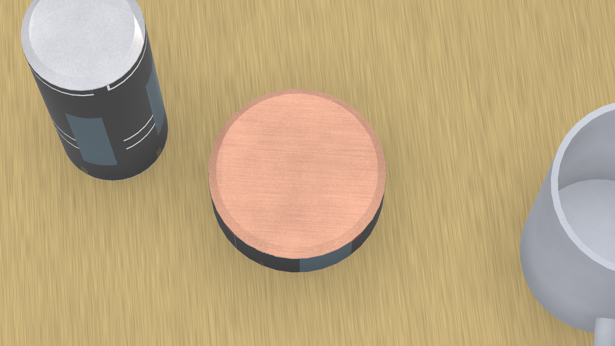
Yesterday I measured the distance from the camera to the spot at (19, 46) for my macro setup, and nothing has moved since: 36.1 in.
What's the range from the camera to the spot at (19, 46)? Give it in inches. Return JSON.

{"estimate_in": 36.1}

